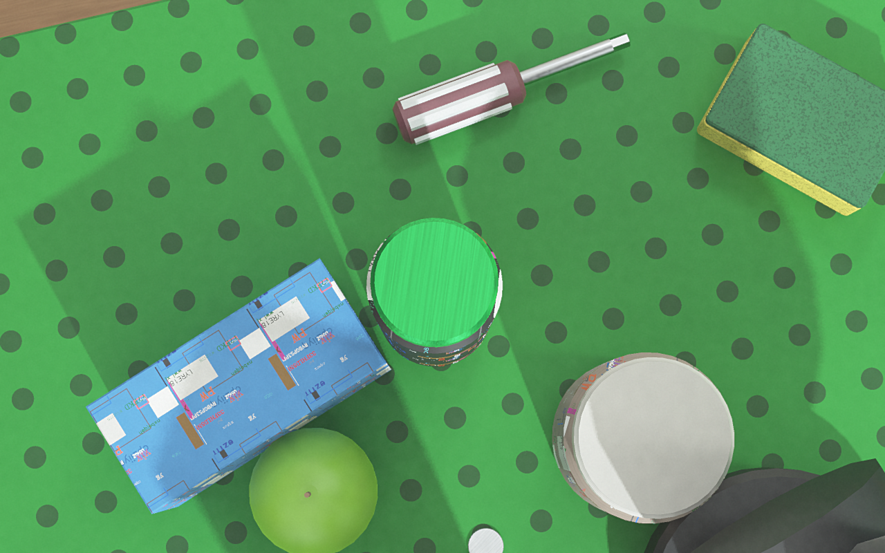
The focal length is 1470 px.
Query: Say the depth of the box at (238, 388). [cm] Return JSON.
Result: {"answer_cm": 71.1}
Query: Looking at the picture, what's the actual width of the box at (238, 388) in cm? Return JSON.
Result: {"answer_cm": 6.3}
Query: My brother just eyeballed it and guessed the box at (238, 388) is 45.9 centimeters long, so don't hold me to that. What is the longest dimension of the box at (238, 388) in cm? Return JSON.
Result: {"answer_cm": 13.3}
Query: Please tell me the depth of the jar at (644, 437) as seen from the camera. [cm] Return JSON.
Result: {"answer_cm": 68.4}
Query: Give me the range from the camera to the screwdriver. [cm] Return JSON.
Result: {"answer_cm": 77.5}
